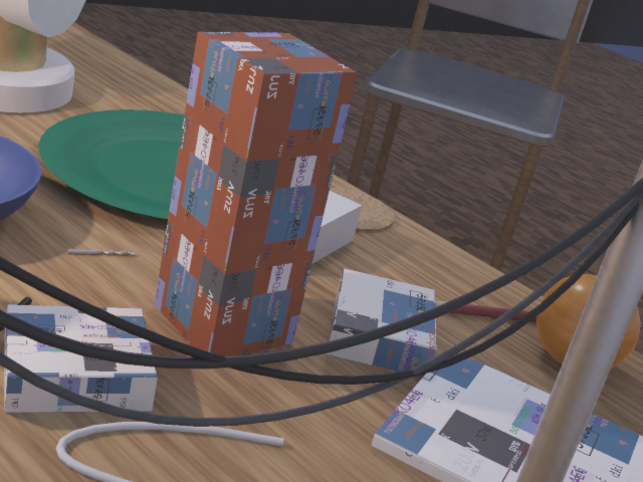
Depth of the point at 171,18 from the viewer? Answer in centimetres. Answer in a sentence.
That's 397.9 centimetres.
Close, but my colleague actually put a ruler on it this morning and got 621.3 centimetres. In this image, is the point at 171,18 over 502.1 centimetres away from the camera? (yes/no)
yes
